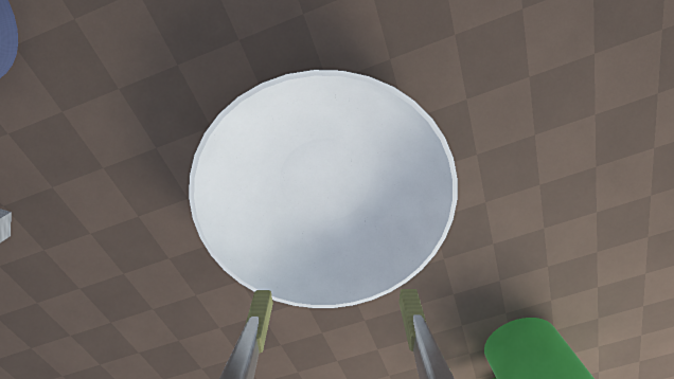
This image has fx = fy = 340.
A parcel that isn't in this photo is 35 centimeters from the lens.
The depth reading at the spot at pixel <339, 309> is 32.4 centimeters.
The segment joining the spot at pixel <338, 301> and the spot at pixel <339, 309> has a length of 7.1 centimeters.
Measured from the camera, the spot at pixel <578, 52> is 23 centimeters away.
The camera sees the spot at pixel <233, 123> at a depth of 21.2 centimeters.
